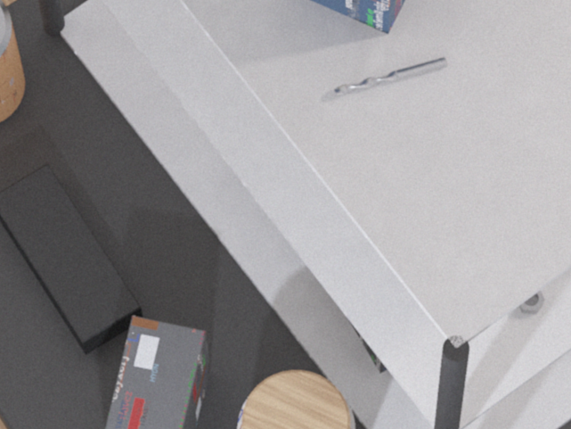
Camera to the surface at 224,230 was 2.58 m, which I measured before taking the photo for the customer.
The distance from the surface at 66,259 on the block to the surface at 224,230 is 0.12 m.
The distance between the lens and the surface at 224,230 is 2.58 m.
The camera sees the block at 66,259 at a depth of 2.55 m.
